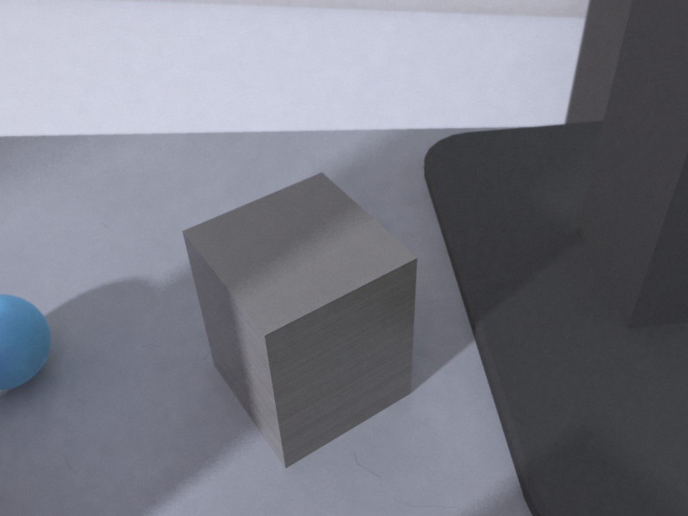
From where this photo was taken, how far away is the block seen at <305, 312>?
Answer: Approximately 20.5 cm.
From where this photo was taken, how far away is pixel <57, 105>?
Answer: 221 cm.
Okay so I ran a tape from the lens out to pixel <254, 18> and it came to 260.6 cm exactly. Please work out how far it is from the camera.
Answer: 260.6 cm from the camera.
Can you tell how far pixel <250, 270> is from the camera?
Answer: 21.8 cm.
